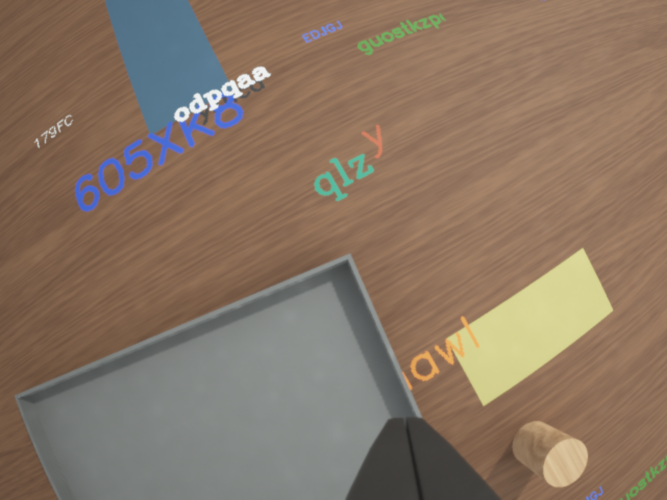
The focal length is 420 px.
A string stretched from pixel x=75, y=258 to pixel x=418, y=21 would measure 287 millimetres.
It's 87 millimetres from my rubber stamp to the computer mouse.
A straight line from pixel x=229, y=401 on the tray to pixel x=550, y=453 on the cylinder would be 181 millimetres long.
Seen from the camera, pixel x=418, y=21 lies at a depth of 267 millimetres.
